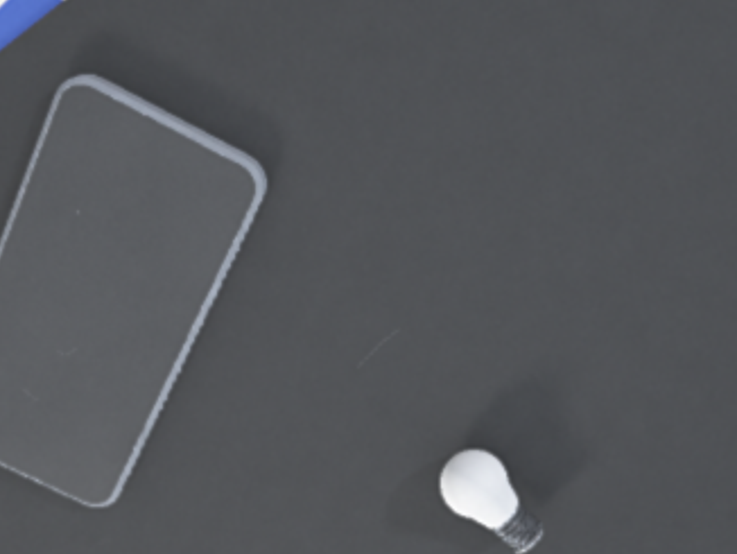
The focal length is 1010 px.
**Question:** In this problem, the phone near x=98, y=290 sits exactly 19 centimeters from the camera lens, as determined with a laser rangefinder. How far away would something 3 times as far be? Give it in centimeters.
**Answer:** 57 centimetres

